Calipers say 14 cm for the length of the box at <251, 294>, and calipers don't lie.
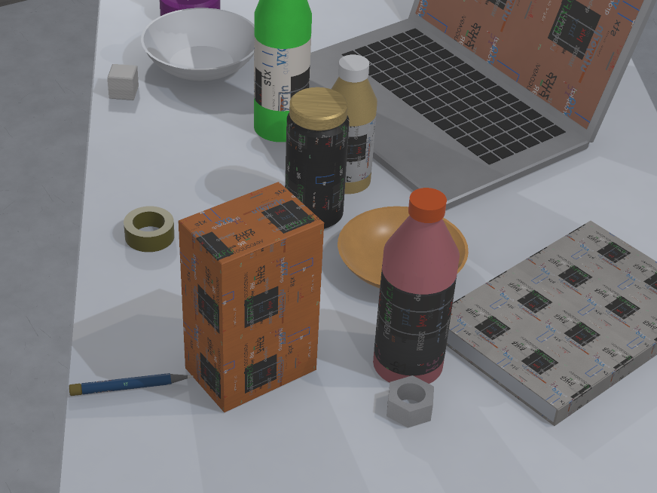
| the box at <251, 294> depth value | 81 cm |
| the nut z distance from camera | 87 cm |
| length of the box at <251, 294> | 14 cm |
